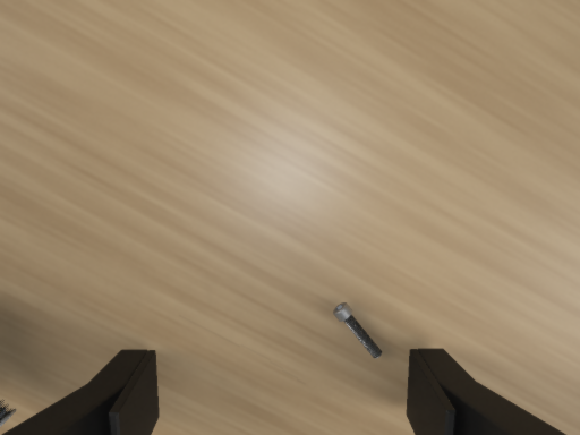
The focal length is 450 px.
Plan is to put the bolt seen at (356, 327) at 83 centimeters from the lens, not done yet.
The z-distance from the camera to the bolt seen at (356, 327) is 12 centimeters.
